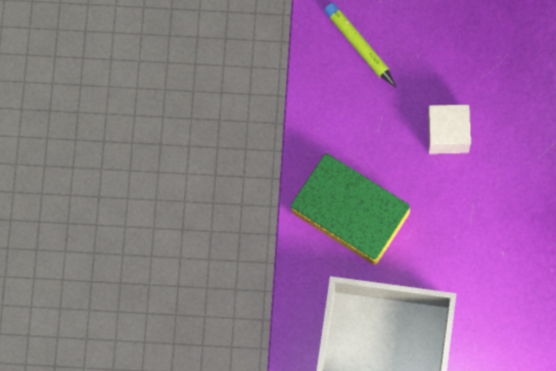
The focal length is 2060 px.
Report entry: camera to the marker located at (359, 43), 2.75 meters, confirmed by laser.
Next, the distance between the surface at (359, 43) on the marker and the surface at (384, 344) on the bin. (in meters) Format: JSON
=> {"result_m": 0.4}
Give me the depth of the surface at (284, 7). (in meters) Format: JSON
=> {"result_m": 3.95}
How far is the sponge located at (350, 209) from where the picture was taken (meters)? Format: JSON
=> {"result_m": 2.67}
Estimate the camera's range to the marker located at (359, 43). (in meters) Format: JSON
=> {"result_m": 2.75}
